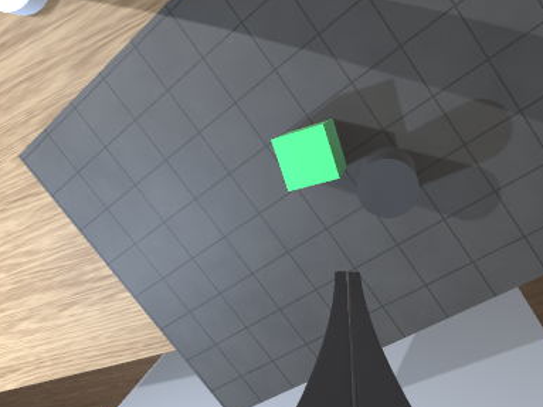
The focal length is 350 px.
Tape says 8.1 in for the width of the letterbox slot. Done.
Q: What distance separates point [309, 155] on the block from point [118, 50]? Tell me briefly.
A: Straight-line distance, point [309, 155] on the block to point [118, 50]: 9.6 in.
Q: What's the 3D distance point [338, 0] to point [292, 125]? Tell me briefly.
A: The distance from point [338, 0] to point [292, 125] is 4.8 in.
